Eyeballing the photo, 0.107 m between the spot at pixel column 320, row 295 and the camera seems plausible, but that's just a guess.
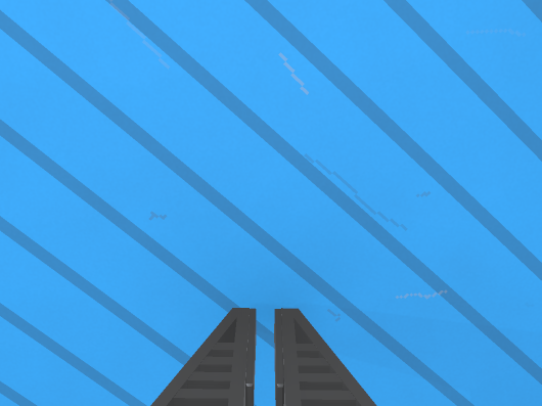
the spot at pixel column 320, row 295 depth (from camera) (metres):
0.149
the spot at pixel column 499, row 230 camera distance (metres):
0.143
